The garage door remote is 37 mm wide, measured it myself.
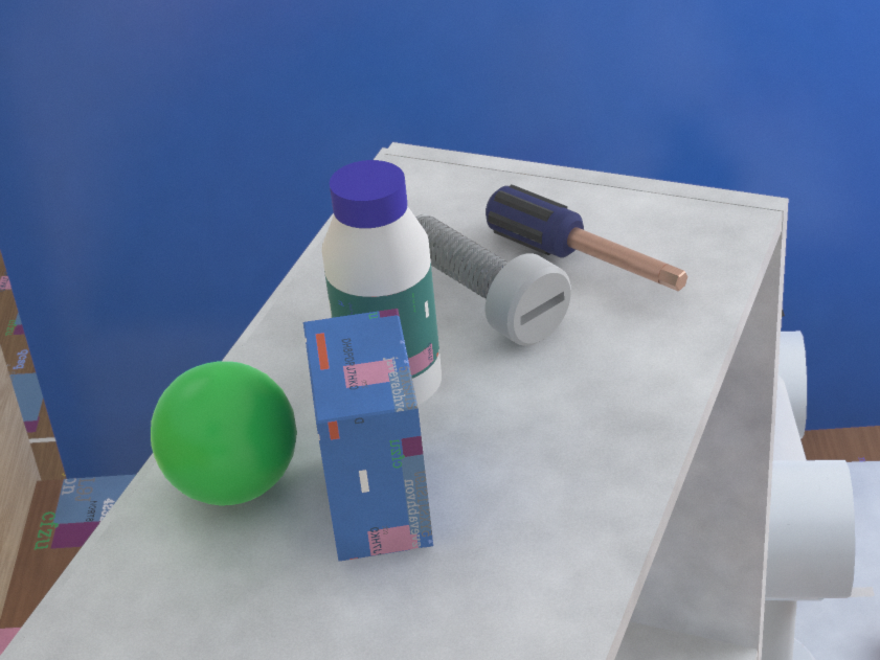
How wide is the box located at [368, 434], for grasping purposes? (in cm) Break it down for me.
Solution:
Distance from the camera: about 61.8 cm
Opposite edges: (319, 441), (420, 427)
Size in the image = sqrt((420 - 319)^2 + (441 - 427)^2) = 102 px
Focal length: about 1710 px
True size = distance from the camera * size in the image / focal length = 61.8 * 102 / 1710 = 3.7 cm
